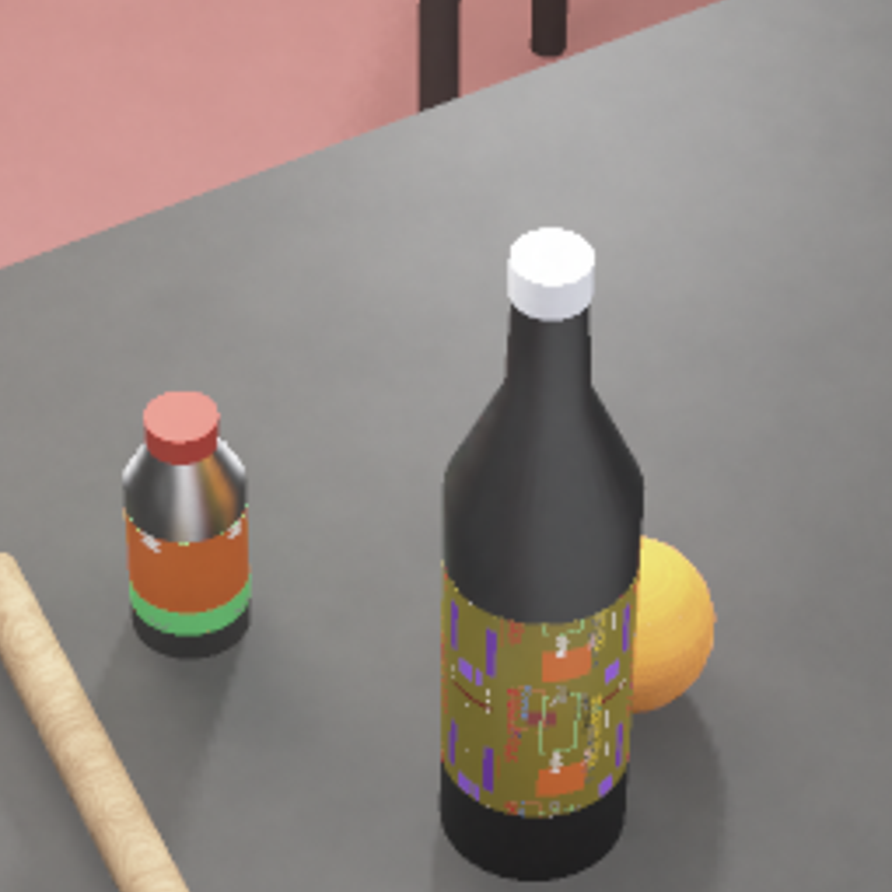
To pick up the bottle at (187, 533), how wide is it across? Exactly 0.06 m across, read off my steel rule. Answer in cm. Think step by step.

Actual size = 6.0 cm, as given
No estimate is needed, so the answer is 6.0 cm.
